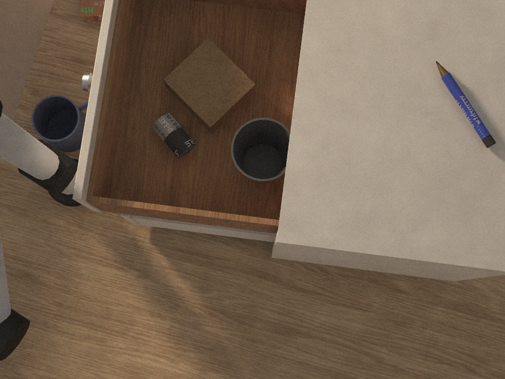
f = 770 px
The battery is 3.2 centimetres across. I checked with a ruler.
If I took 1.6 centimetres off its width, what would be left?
1.6 centimetres
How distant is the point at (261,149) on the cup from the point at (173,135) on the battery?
13.4 centimetres
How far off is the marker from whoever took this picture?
101.2 centimetres
